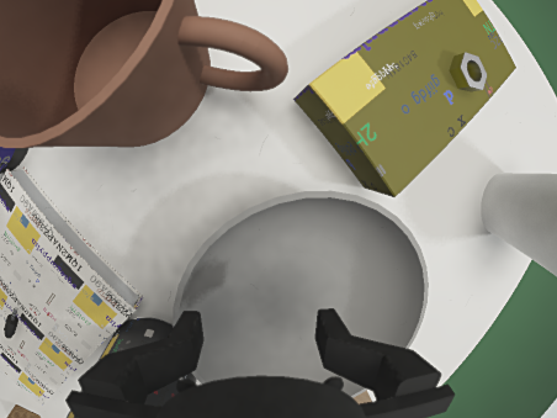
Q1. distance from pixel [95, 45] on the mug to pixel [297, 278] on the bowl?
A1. 0.193 metres

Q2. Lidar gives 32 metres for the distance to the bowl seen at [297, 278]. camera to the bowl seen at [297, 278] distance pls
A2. That 32 metres doesn't fit this picture. I'd estimate 0.172 metres.

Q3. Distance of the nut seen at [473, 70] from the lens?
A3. 0.122 metres

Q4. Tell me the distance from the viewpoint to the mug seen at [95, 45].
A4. 0.127 metres

